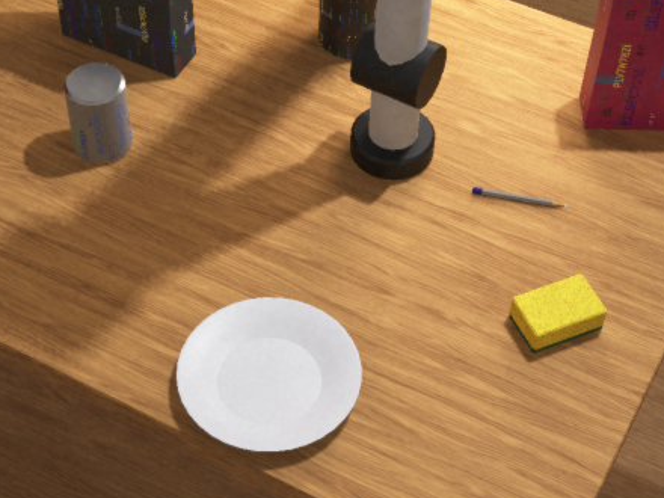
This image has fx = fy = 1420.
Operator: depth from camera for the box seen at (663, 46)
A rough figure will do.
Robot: About 1.7 m.
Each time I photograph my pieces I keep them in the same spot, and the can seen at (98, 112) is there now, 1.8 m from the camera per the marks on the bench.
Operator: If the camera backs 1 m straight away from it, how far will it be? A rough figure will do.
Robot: 2.8 m.
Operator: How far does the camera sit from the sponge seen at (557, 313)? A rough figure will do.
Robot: About 1.7 m.
